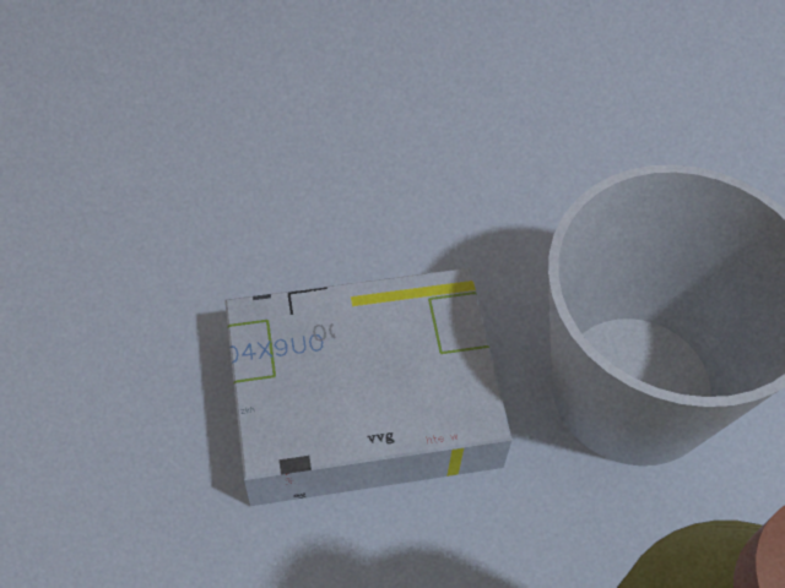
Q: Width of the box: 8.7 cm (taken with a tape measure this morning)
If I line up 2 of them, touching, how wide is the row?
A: 17.4 cm.
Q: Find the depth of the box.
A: 36.5 cm.
